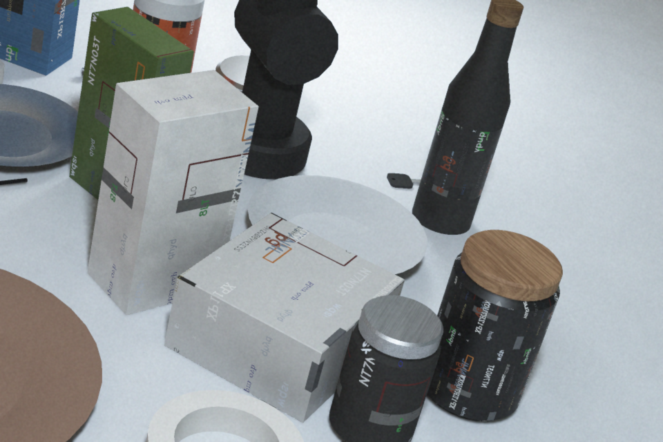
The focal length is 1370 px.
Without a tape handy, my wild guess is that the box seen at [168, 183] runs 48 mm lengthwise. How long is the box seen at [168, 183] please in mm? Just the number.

193

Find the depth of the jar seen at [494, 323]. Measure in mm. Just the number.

1027

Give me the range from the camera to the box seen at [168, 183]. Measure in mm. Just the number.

1047

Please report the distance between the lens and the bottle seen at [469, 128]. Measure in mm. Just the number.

1258

